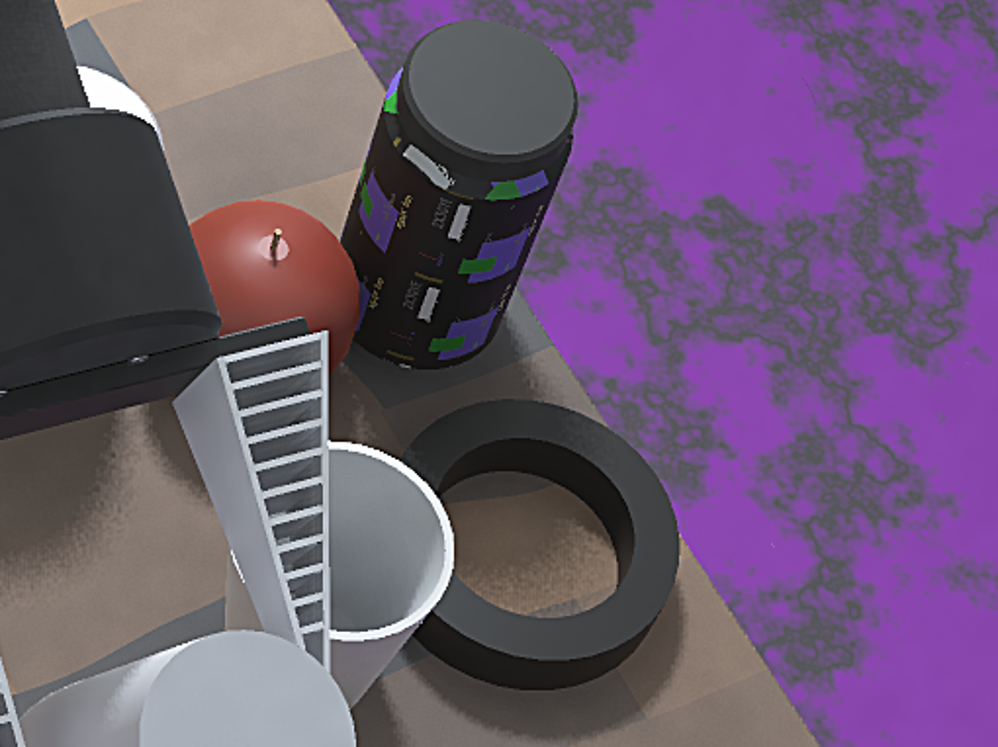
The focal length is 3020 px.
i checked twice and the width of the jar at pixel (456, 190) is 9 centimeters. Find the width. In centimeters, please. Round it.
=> 9 centimeters.
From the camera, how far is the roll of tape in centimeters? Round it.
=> 151 centimeters.
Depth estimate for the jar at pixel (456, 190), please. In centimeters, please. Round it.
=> 142 centimeters.
